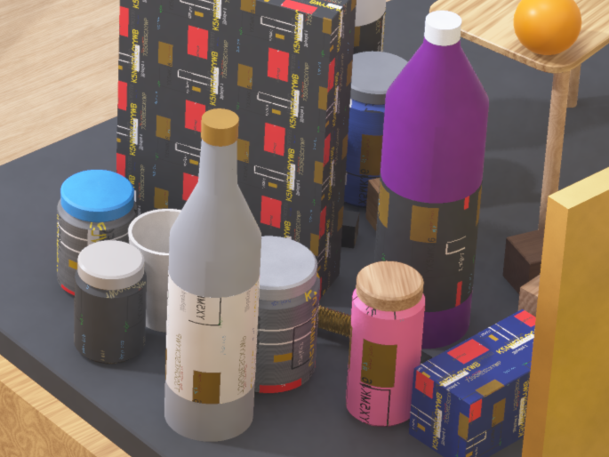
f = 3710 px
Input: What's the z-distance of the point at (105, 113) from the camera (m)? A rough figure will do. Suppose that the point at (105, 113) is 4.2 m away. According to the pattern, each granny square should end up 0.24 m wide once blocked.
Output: 4.2 m
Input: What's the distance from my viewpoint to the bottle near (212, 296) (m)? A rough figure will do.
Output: roughly 2.6 m
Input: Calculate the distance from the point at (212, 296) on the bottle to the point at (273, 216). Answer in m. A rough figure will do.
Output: roughly 0.2 m
